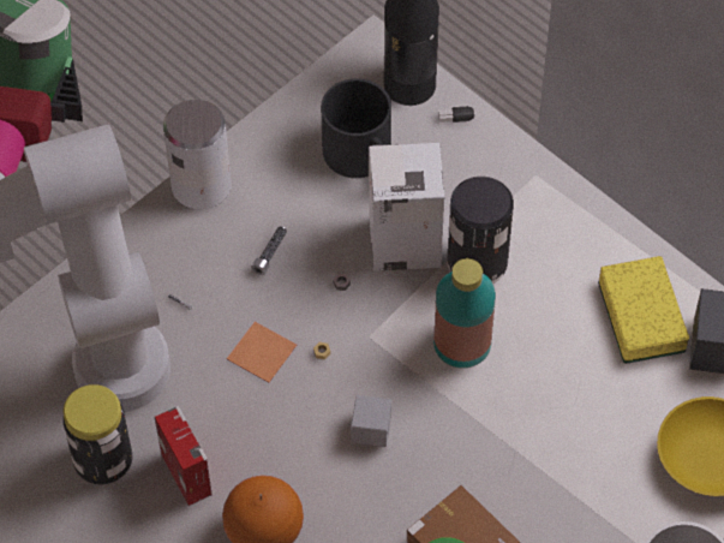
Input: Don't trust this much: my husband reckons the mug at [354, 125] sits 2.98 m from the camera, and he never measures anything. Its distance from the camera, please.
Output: 2.42 m
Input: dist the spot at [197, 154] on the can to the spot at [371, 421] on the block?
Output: 0.34 m
